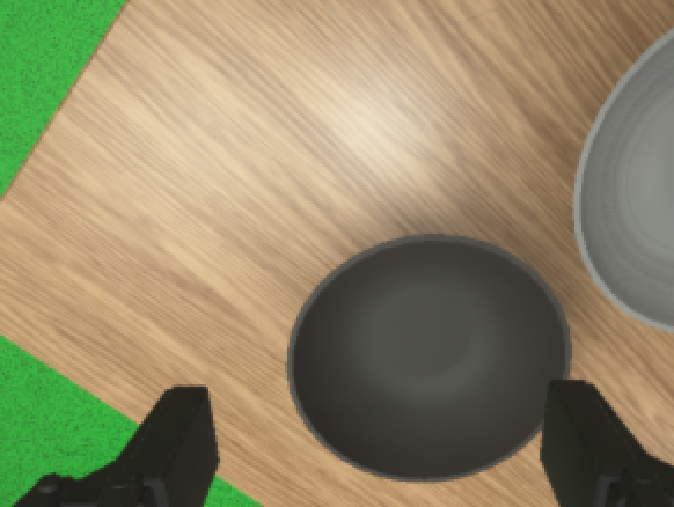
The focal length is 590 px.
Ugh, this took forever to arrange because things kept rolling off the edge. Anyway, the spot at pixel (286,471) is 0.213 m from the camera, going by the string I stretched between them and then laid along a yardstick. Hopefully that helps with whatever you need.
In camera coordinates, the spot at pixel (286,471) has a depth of 0.213 m.
